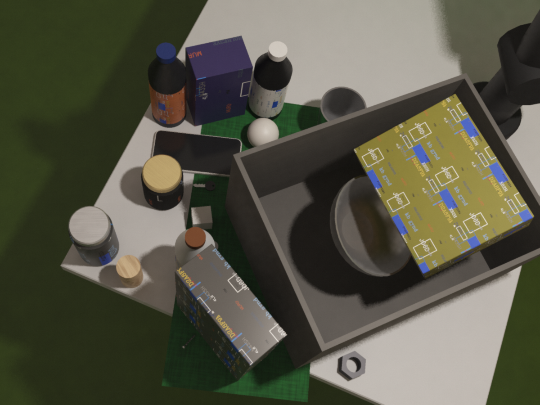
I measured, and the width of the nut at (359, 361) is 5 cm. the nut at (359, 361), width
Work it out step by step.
Physical span = 5.0 cm (from the question)
So the width is 5.0 cm.
